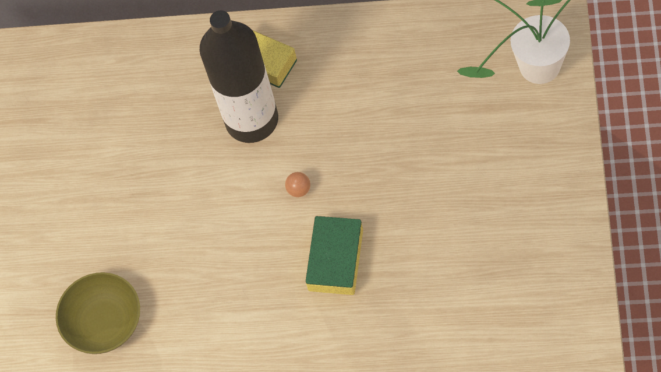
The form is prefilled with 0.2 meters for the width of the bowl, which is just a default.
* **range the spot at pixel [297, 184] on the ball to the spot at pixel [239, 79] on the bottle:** 0.21 meters
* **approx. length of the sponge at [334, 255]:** 0.12 meters
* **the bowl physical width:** 0.13 meters
